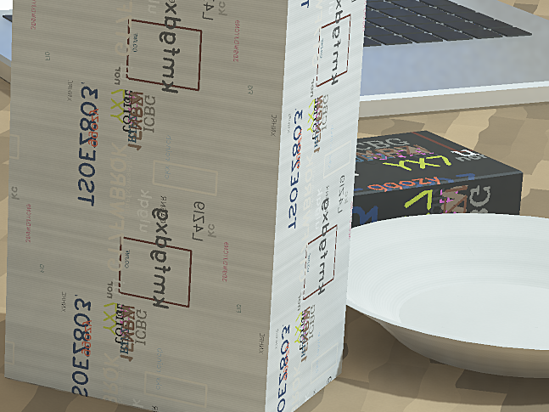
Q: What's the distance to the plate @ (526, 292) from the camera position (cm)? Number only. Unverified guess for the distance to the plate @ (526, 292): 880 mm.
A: 87.3
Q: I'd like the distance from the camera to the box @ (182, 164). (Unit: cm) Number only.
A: 72.3
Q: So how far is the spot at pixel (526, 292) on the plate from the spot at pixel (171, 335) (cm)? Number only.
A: 18.4
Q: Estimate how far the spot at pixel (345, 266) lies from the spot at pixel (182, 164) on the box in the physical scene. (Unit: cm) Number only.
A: 8.2
